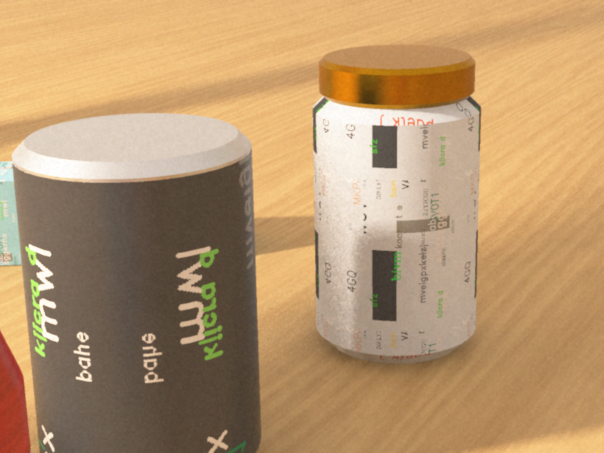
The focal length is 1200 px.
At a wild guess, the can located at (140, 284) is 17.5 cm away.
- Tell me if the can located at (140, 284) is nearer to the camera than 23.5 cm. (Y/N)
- N.
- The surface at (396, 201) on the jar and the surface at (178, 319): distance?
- About 12.1 cm.
